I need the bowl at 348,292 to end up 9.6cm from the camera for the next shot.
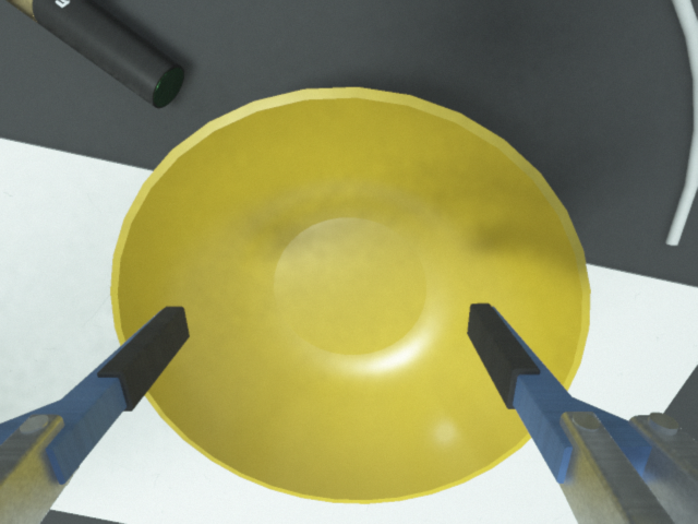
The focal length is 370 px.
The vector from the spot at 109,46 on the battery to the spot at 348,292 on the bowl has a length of 14.6cm.
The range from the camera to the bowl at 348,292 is 19.6cm.
